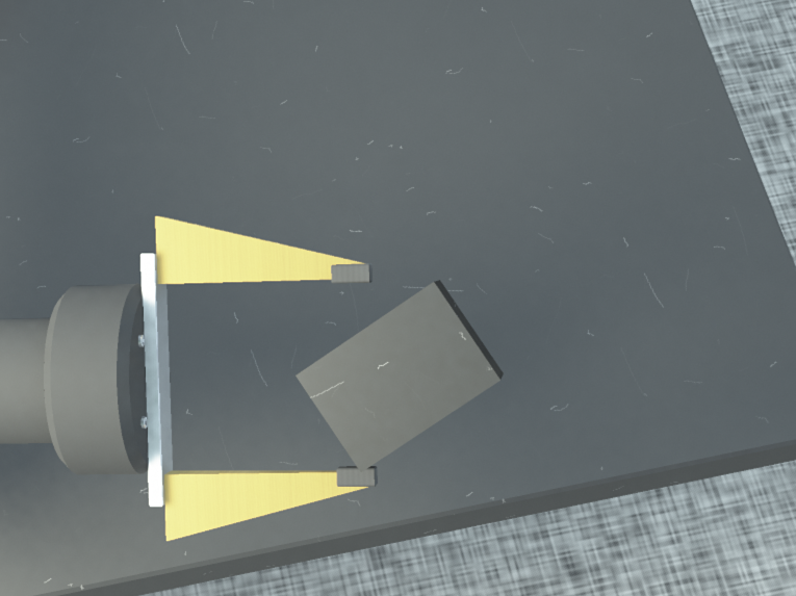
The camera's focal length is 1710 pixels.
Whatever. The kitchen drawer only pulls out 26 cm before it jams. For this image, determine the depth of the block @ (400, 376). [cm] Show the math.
Actual span ~ 4.7 cm
Edge pixels: (367, 327), (433, 424)
Span in the image = sqrt((433 - 367)**2 + (424 - 327)**2) = 117 px
Depth = focal length * actual span / span in the image = 1710 * 4.7 / 117 = 68.7 cm
